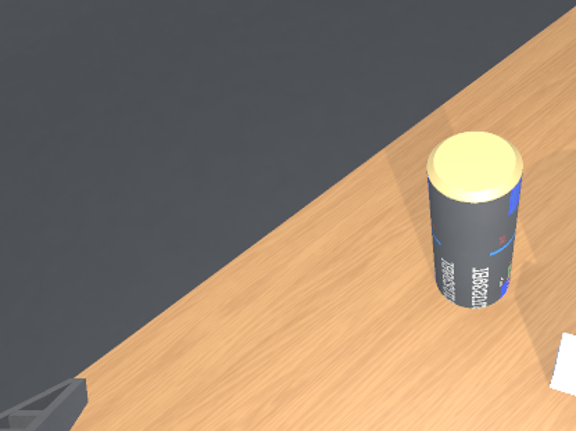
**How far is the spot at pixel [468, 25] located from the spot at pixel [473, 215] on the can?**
139.2 centimetres.

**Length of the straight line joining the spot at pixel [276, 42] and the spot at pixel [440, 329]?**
143.3 centimetres.

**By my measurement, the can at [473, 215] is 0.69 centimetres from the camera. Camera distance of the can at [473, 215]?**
0.69 centimetres can't be right. It looks like about 32.3 centimetres.

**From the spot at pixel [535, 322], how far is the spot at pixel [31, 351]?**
114 centimetres.

